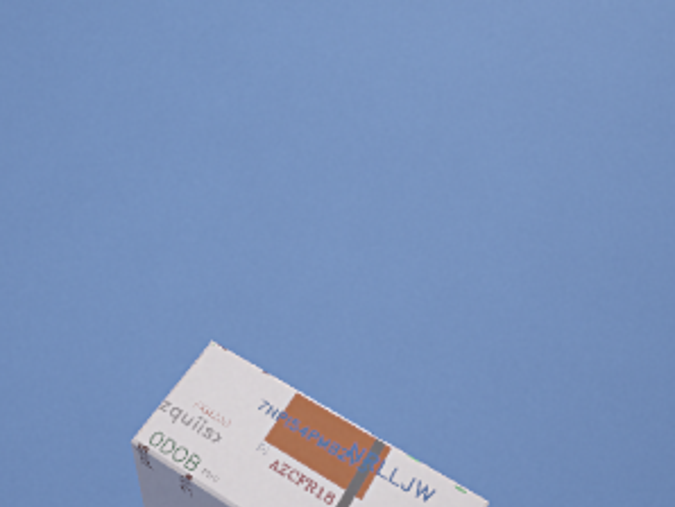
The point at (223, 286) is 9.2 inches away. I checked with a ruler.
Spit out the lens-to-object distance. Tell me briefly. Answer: Depth: 9.2 inches.
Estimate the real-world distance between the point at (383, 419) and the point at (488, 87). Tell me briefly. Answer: 5.7 inches
